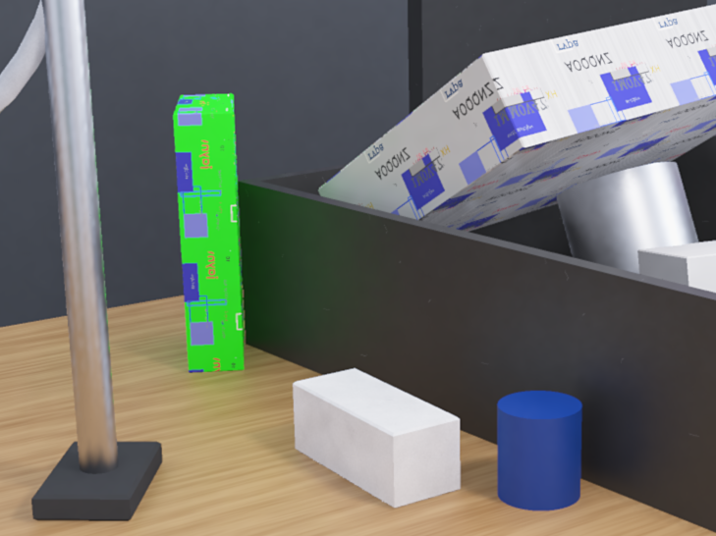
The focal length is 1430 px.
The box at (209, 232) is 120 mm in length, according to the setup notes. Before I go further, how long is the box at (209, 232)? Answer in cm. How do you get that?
True size ~ 12.0 cm (as stated)
No estimate is needed, so the answer is 12.0 cm.
